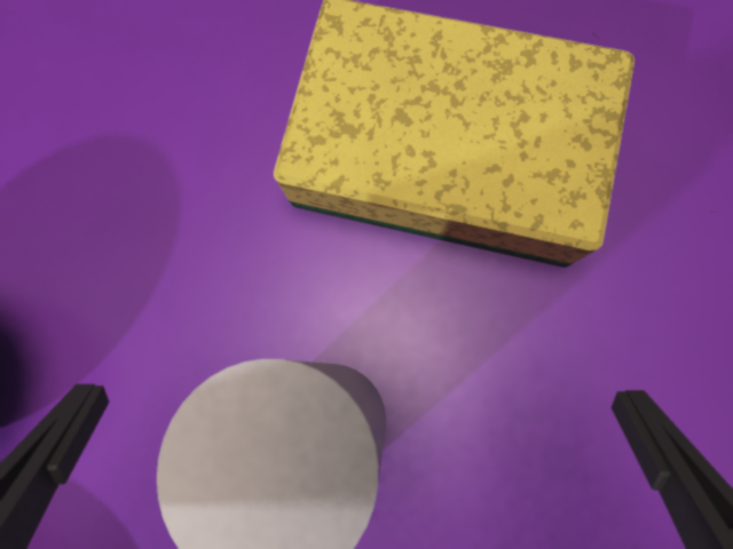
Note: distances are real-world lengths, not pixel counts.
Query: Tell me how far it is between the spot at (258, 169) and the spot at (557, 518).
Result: around 15 cm
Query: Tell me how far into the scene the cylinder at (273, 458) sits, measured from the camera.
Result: around 8 cm
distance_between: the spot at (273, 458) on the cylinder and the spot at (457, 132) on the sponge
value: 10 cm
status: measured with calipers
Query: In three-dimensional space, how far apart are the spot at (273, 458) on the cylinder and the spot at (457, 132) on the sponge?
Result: 10 cm
